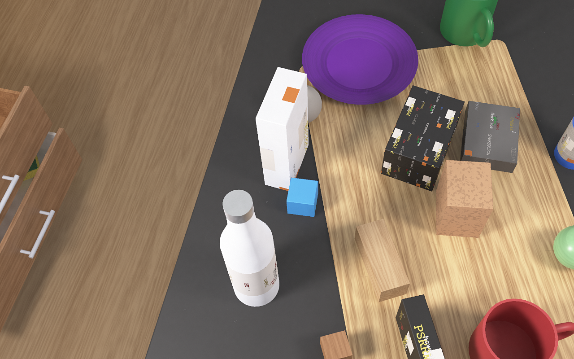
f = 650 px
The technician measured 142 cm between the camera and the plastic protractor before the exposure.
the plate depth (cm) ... 102
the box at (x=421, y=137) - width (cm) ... 8
